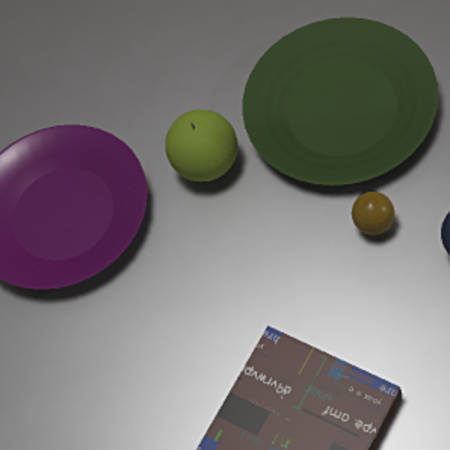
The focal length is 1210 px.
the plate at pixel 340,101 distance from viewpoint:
118.6 cm
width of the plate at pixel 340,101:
18.9 cm
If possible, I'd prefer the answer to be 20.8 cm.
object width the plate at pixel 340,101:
18.9 cm
